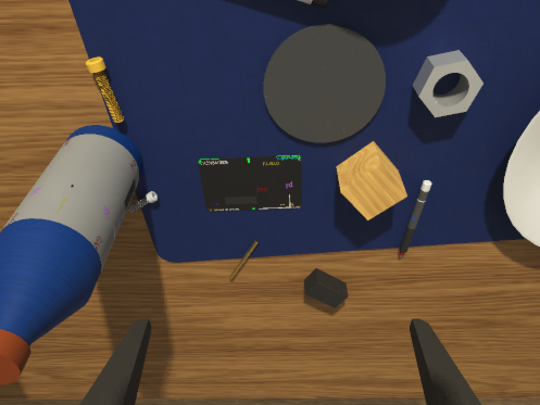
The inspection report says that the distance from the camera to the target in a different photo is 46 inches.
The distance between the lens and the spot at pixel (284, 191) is 16.1 inches.
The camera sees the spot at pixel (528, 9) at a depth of 12.5 inches.
